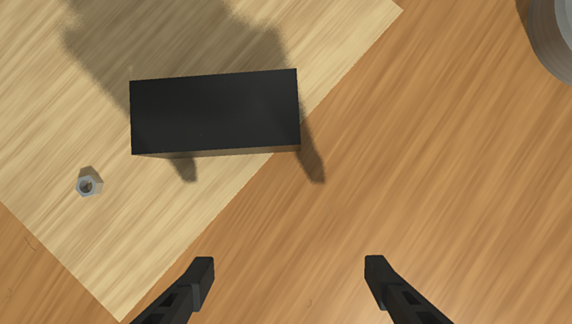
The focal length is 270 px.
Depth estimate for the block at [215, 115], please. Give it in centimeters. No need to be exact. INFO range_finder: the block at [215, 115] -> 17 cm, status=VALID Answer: 17 cm.
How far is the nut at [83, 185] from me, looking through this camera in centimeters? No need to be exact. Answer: Around 22 cm.
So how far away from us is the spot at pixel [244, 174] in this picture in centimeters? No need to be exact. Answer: Around 22 cm.
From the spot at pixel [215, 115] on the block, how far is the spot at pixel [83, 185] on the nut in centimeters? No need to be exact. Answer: Around 14 cm.
